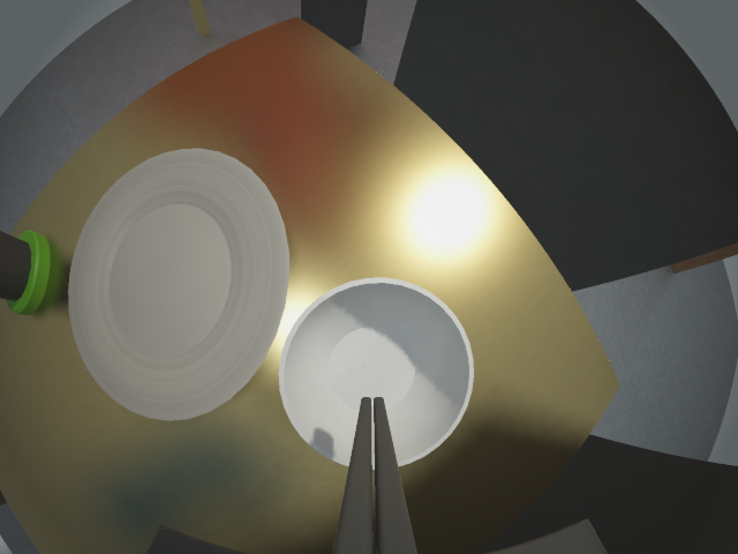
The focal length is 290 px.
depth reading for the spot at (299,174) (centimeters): 21
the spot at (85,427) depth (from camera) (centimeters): 14
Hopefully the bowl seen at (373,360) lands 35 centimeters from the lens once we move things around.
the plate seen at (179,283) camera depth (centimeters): 18
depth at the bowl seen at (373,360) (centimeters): 19
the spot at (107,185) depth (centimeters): 19
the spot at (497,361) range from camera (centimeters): 20
